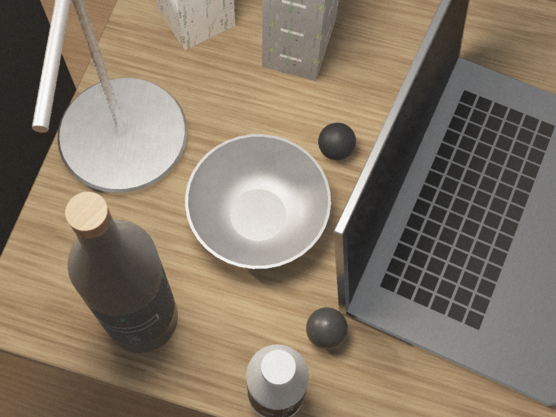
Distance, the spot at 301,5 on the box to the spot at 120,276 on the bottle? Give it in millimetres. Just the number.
359
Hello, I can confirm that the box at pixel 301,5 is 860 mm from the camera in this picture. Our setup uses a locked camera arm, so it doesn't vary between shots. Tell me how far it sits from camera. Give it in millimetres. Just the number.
860
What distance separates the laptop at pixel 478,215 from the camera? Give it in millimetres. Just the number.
915
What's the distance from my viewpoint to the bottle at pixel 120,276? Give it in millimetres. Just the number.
670
